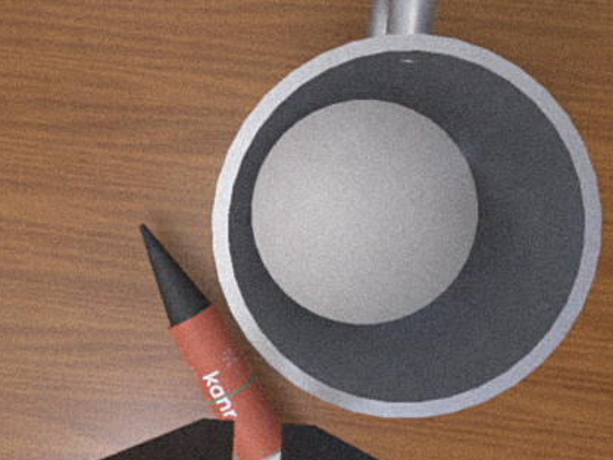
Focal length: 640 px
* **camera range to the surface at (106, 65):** 19.6 centimetres
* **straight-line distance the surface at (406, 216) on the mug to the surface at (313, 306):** 3.9 centimetres
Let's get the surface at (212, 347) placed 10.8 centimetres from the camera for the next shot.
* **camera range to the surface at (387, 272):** 19.8 centimetres
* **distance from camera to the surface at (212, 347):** 18.6 centimetres
